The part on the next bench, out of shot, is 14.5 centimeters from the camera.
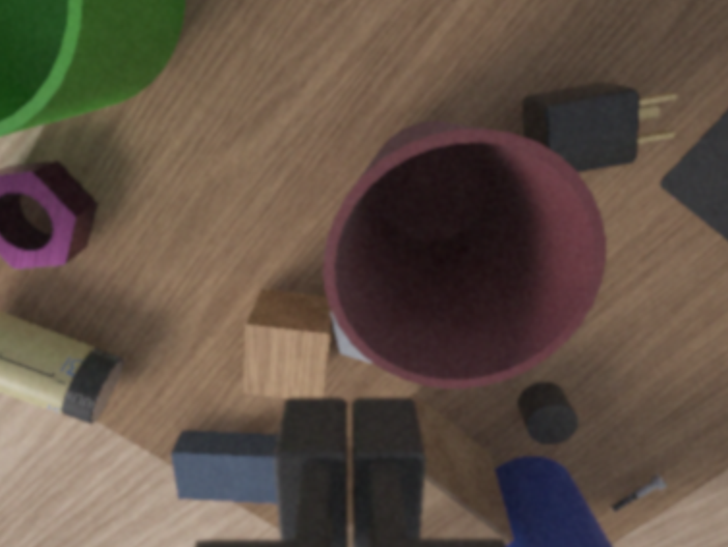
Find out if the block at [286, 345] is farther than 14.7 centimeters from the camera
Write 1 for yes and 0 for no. 1
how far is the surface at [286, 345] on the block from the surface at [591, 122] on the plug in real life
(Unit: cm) About 13.7 centimeters apart.
